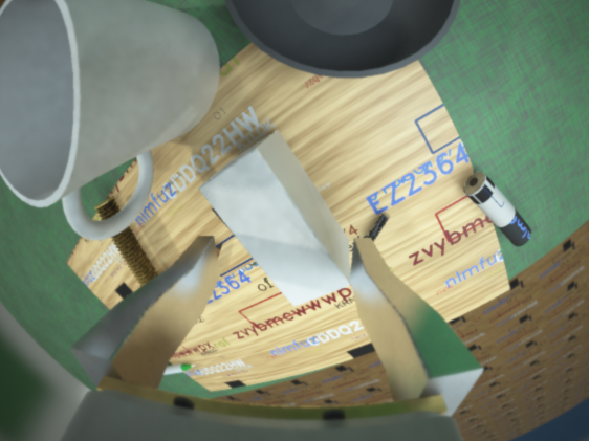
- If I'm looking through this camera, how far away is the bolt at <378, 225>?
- roughly 6.8 inches
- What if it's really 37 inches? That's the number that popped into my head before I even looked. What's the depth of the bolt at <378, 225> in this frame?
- roughly 6.8 inches
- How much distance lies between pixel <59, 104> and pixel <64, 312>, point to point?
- roughly 15.4 inches
